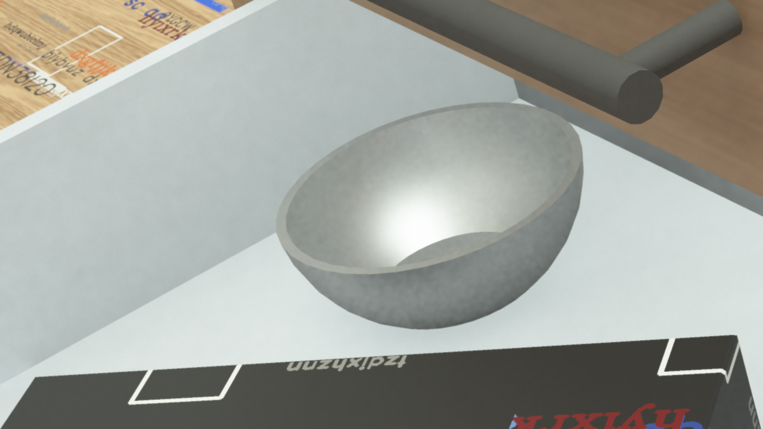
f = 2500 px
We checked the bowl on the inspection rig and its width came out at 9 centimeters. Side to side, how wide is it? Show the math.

True size = 9.0 cm (your figure)
No estimate is needed, so the answer is 9.0 cm.
